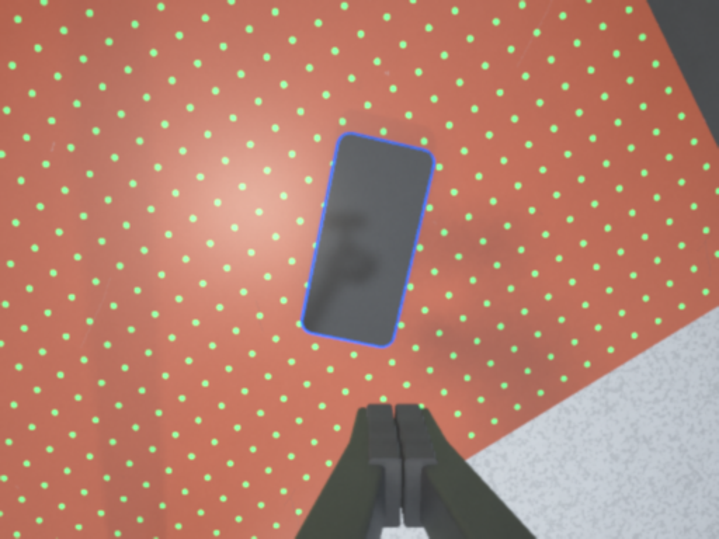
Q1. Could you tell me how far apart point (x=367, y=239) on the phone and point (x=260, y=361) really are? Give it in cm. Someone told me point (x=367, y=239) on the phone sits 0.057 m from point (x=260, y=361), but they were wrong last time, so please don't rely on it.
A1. It comes to 12.2 centimetres.

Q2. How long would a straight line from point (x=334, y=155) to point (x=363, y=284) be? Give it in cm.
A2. I get 9.3 centimetres.

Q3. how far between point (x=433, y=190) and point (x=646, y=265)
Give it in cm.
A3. I get 17.3 centimetres.

